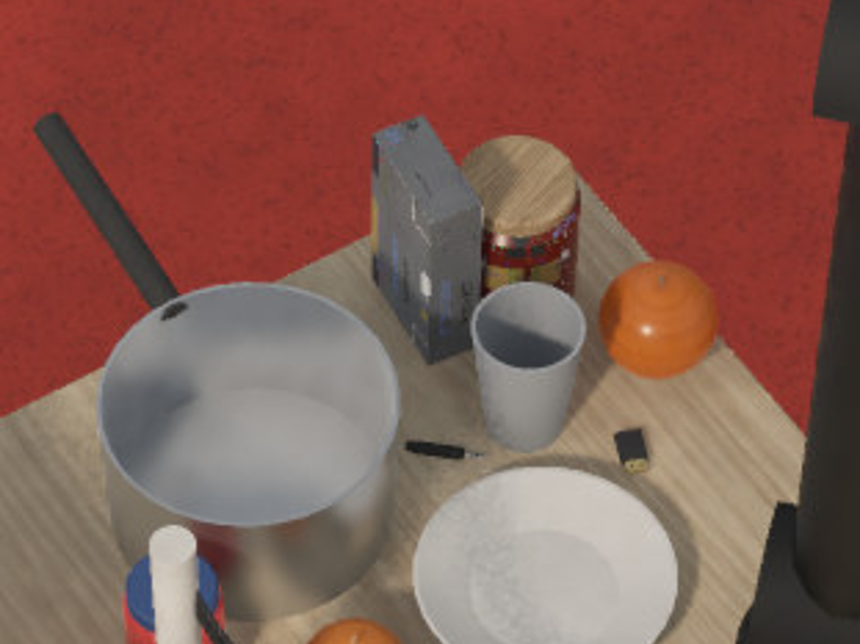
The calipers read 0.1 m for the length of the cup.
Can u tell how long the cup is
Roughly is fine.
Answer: 0.1 m
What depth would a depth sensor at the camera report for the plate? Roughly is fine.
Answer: approximately 2.4 m
